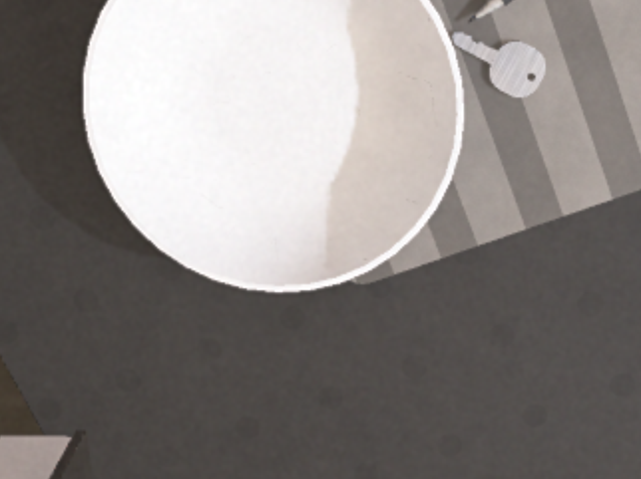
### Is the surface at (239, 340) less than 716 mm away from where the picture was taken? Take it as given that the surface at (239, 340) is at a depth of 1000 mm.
No

